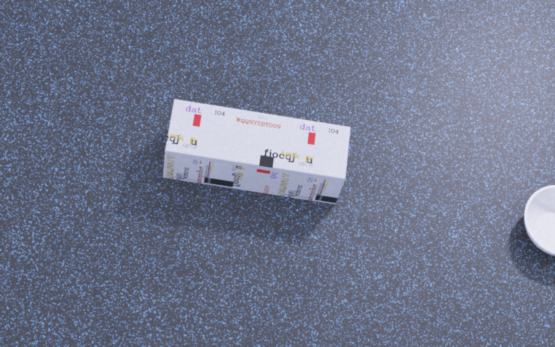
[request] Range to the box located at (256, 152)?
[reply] Maybe 1.34 m.
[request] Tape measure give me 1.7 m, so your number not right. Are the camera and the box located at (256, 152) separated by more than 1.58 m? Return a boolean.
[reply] True
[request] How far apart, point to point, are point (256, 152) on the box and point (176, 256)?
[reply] 0.19 m
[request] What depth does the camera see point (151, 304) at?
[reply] 1.68 m.
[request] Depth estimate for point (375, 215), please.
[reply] The depth is 1.78 m.
